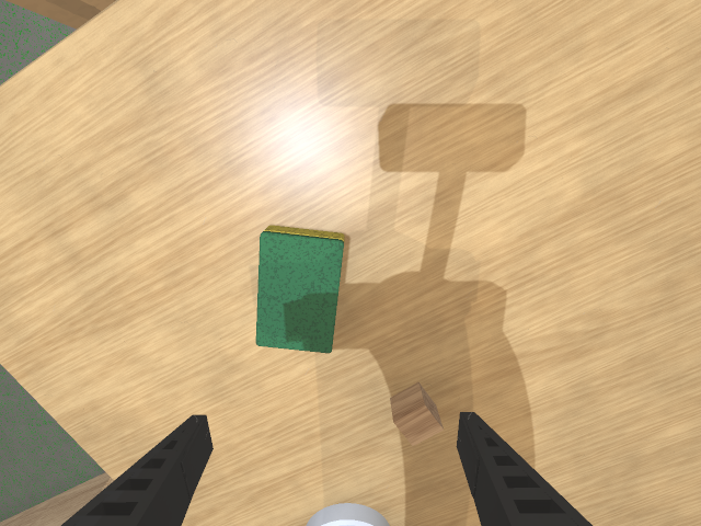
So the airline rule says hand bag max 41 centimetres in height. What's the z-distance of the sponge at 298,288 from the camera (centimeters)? 26.6
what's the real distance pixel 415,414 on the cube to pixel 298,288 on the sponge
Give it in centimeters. 14
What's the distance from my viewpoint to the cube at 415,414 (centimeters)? 29.6
